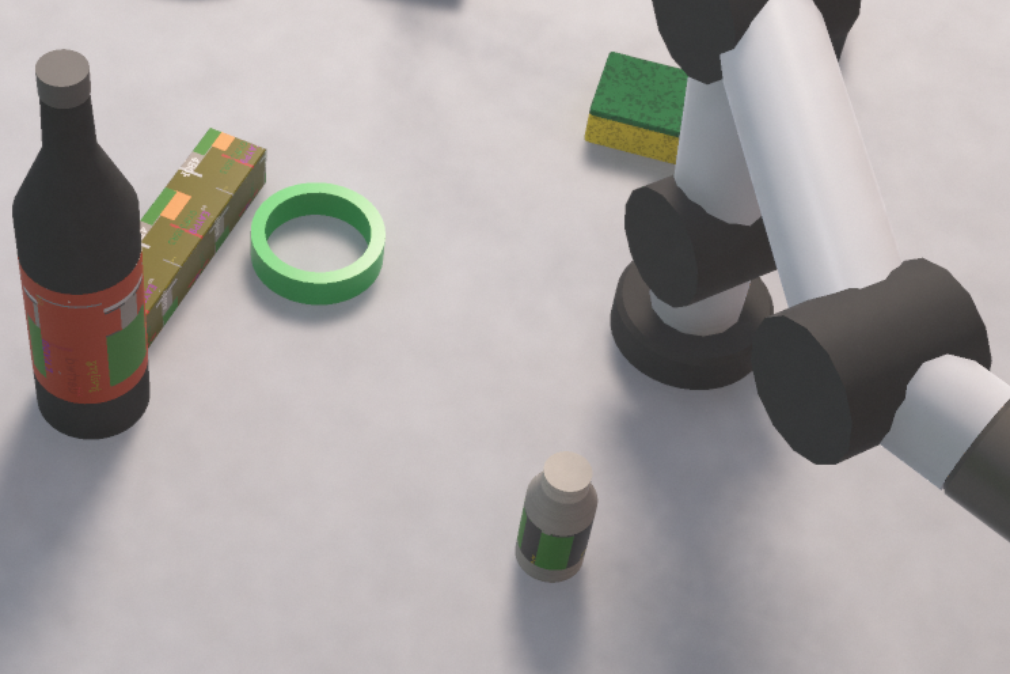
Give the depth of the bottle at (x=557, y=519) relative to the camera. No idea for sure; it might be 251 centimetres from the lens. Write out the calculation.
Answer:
Real span ≈ 4.4 cm
Edge pixels: (522, 509), (593, 524)
Span in the image = sqrt((593 - 522)^2 + (524 - 509)^2) = 73 px
Focal length ≈ 1960 px
Depth = focal length * real span / span in the image = 1960 * 4.4 / 73 = 118.1 cm
